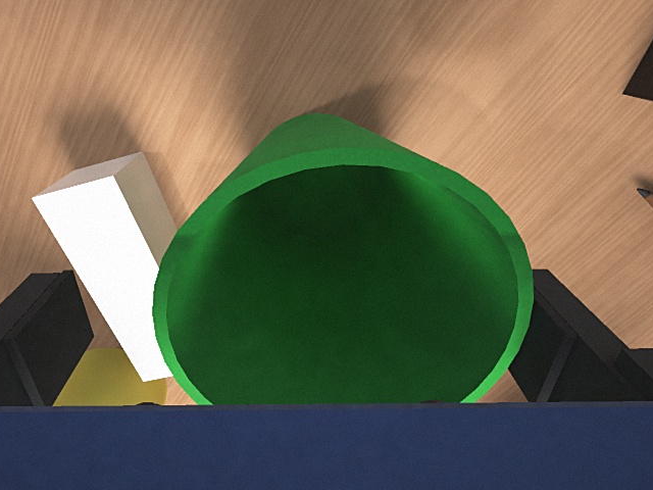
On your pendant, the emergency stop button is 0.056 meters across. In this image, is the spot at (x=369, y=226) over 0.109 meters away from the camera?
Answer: Yes.
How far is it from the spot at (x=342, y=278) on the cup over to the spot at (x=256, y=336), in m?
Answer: 0.047 meters.
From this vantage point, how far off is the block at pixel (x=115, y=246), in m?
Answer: 0.148 meters.
